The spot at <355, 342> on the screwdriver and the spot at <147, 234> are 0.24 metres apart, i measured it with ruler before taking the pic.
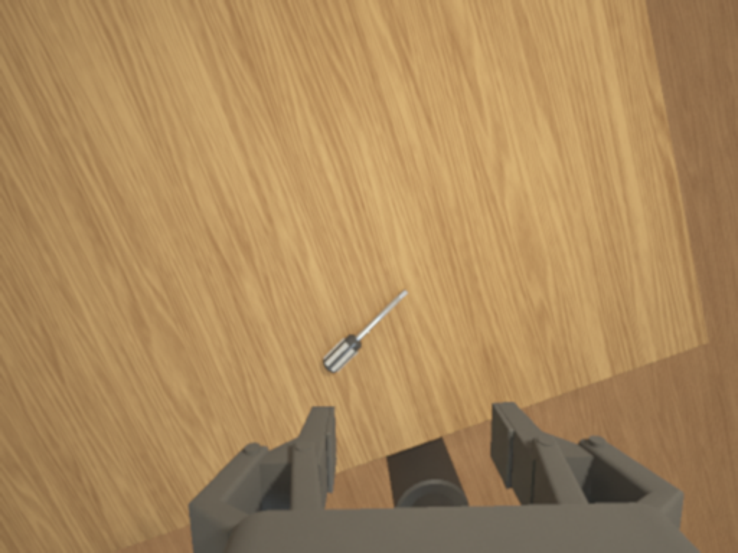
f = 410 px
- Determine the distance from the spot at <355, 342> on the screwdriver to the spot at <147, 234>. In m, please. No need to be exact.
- 0.24 metres
